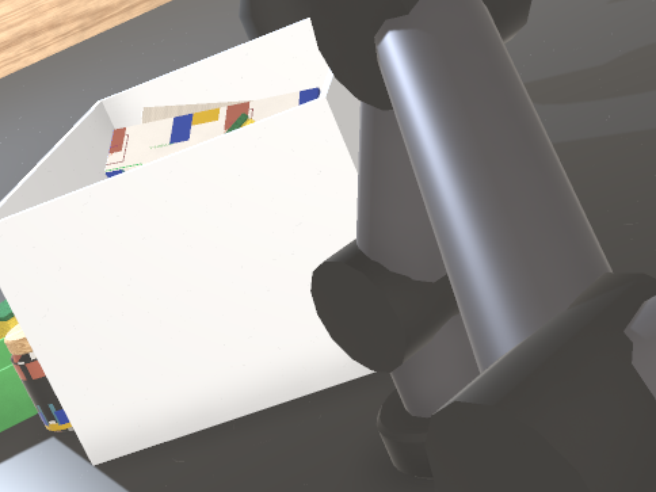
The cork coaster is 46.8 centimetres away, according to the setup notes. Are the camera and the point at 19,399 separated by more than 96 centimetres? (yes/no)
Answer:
yes
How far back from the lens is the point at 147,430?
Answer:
109.4 centimetres
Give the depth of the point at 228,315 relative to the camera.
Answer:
105.1 centimetres
